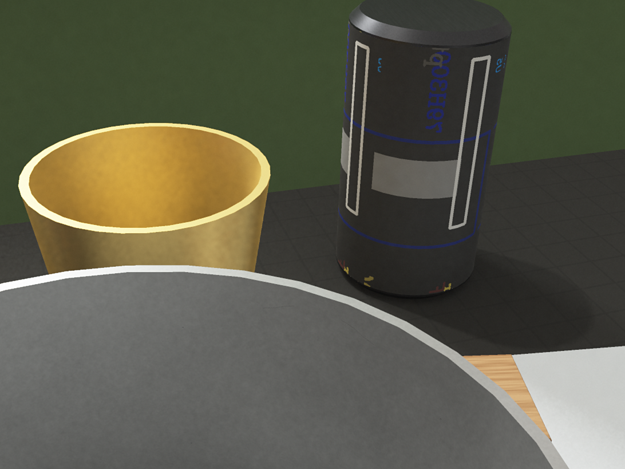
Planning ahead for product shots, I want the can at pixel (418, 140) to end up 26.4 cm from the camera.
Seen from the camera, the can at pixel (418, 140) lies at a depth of 31.5 cm.
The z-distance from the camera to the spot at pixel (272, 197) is 43.9 cm.
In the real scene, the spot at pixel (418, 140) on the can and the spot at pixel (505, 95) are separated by 47.4 cm, point to point.
